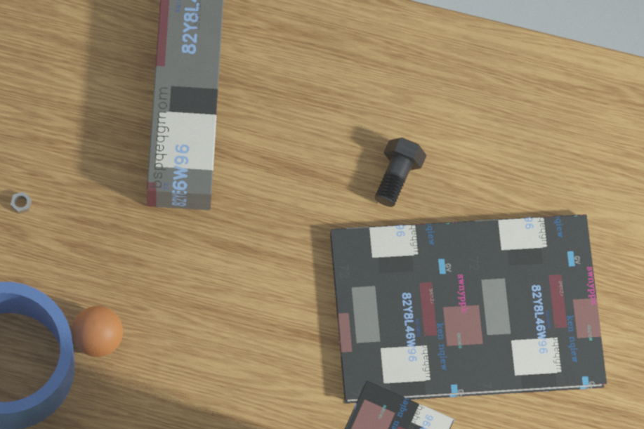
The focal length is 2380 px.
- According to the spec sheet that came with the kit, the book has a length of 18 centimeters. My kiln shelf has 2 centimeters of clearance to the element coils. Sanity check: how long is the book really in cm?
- 18 centimeters
